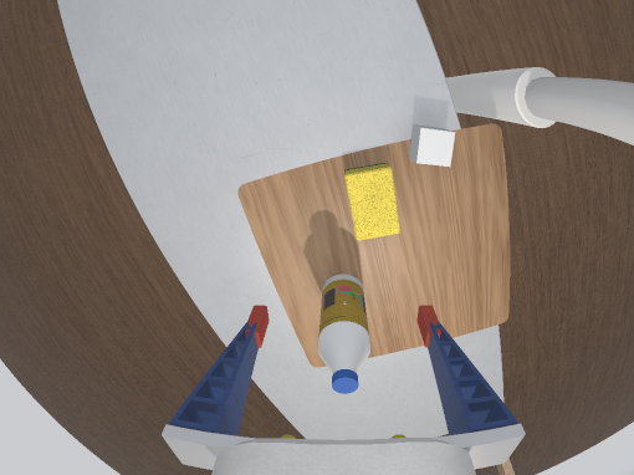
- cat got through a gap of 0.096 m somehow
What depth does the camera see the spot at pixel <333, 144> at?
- 0.419 m
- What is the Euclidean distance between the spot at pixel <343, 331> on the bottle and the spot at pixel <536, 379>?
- 2.409 m
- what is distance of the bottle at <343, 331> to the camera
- 0.376 m
